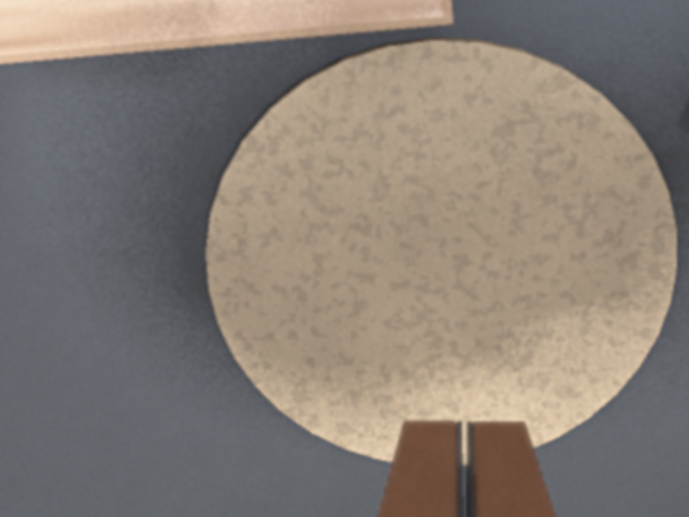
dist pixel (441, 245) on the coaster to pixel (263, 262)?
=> Around 3.4 cm.
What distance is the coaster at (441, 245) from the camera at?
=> About 13.6 cm from the camera.
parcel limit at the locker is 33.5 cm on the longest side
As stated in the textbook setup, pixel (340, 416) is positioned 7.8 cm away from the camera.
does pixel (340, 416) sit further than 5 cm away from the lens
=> yes
